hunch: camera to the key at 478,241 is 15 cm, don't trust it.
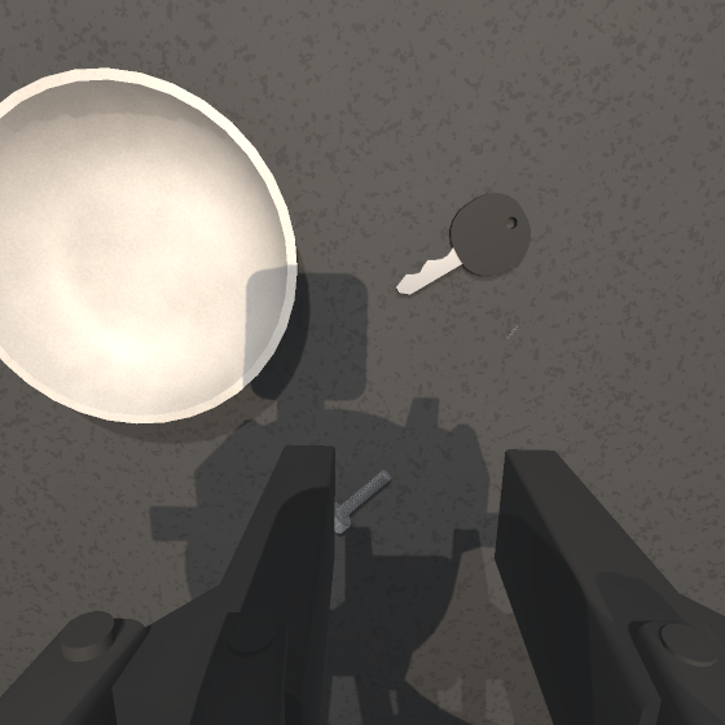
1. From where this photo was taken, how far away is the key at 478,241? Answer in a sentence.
The distance from the camera to the key at 478,241 is 18.5 cm.
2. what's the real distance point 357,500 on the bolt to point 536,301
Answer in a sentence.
In the real scene, point 357,500 on the bolt and point 536,301 are separated by 10.1 cm, point to point.
